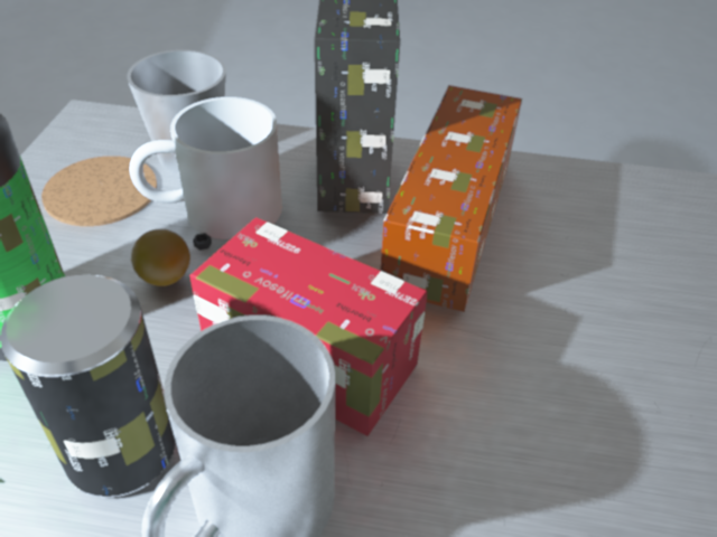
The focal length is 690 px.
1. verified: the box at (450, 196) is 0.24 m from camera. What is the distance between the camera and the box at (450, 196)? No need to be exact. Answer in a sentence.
The camera is 0.24 m from the box at (450, 196).
